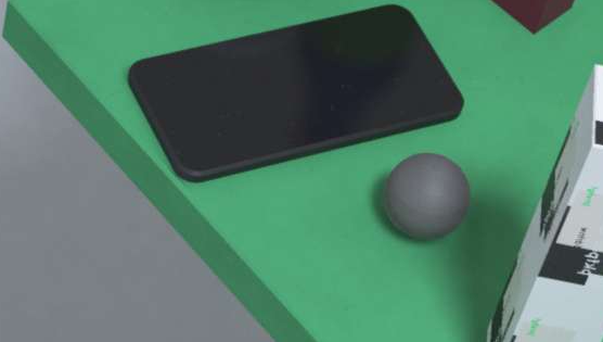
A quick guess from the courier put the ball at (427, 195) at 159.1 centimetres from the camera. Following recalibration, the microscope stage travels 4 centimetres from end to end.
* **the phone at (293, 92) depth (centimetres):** 130.1
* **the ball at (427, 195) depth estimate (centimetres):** 124.1
